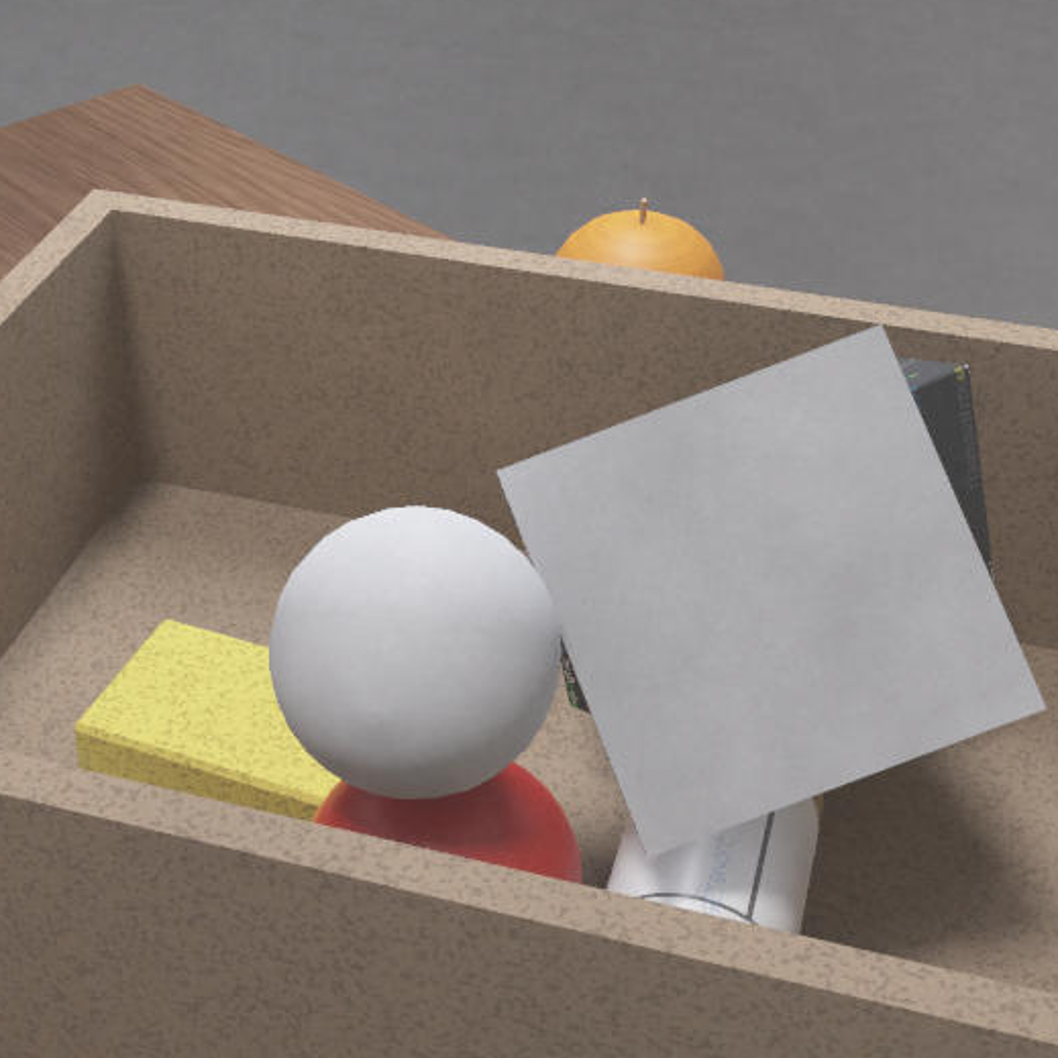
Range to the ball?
About 43.5 cm.
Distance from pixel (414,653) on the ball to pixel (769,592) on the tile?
About 10.1 cm.
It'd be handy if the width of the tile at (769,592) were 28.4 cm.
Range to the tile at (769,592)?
About 47.4 cm.
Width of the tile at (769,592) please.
About 10.6 cm.
